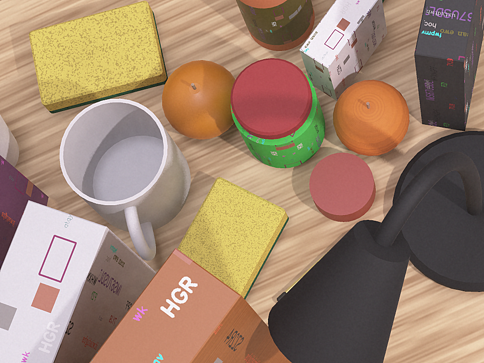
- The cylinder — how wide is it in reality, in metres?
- ~0.052 m
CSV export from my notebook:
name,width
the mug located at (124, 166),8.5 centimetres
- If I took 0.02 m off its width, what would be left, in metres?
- 0.065 m
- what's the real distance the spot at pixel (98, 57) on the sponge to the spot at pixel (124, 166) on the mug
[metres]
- ~0.096 m
